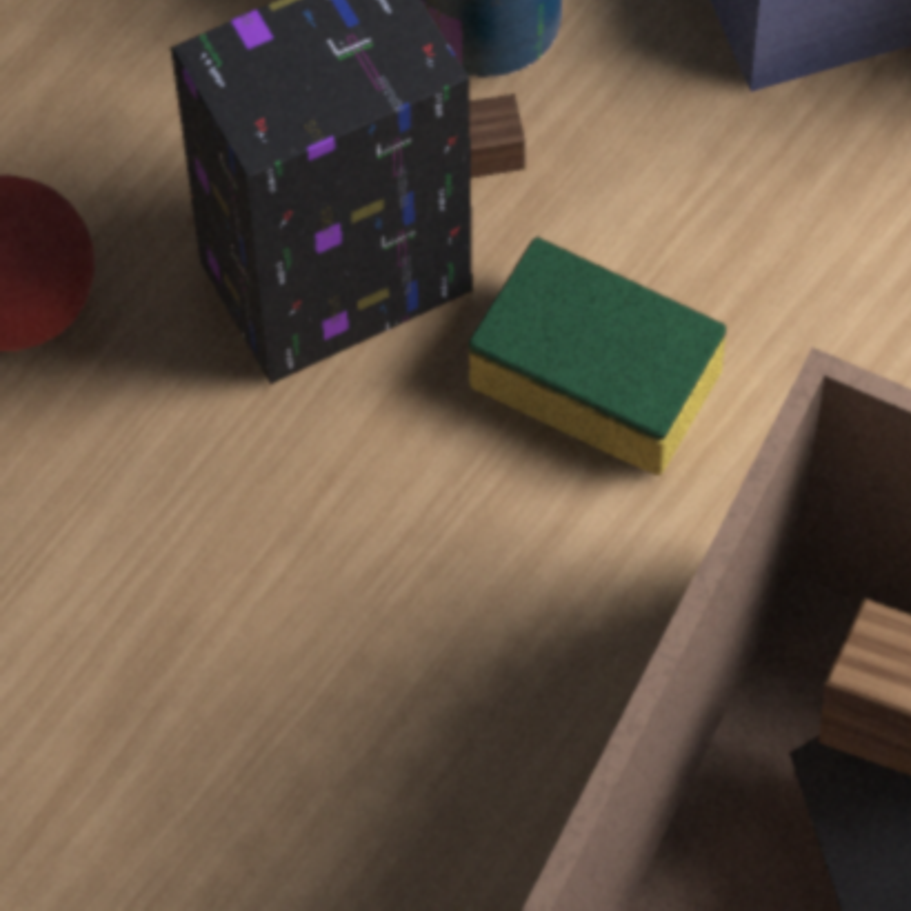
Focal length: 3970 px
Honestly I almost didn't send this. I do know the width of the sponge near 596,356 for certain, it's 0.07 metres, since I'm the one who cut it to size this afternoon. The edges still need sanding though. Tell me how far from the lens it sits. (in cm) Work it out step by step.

Physical size ≈ 7.0 cm (your figure)
Opposite edges: (491, 305), (700, 404)
Apparent size = √((700 − 491)² + (404 − 305)²) = 231 px
Depth = focal length × physical size / apparent size = 3970 × 7.0 / 231 = 120.3 cm
